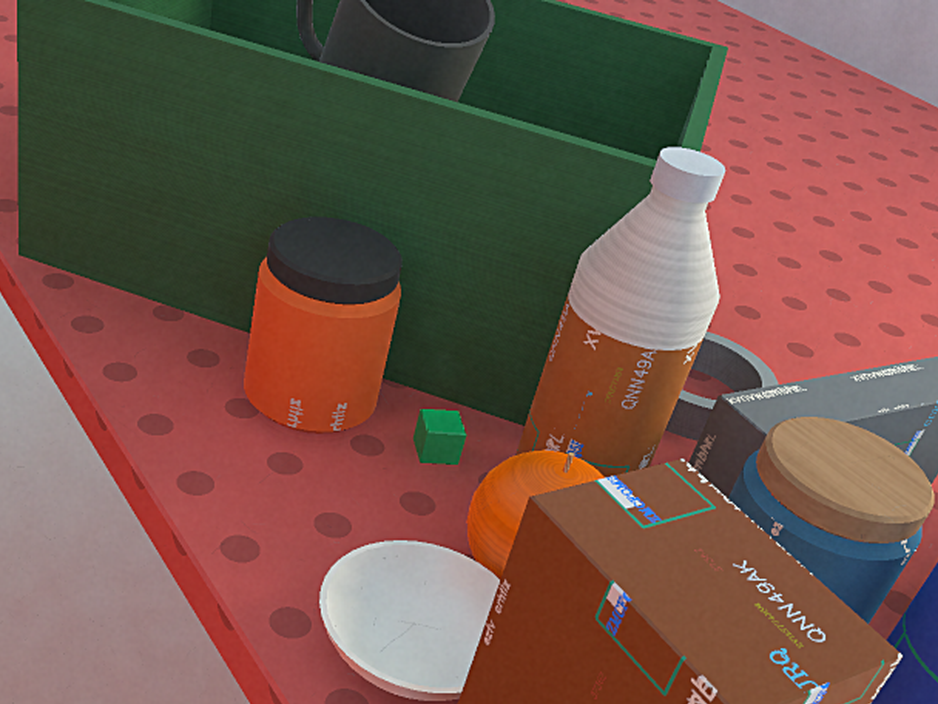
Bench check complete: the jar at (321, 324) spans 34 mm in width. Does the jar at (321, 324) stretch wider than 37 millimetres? No
